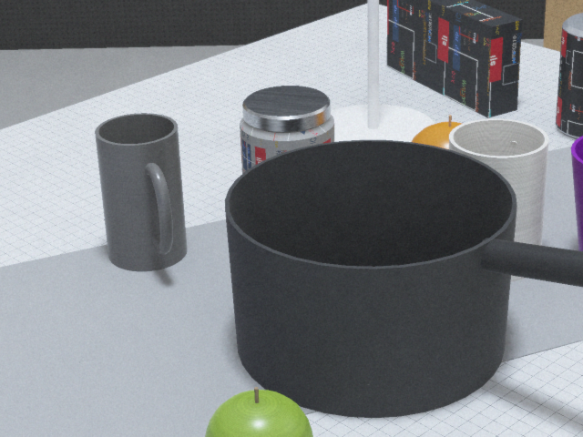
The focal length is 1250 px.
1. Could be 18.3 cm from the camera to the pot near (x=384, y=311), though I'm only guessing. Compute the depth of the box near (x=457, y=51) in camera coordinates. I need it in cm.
129.8 cm
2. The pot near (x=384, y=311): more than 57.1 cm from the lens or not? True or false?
true
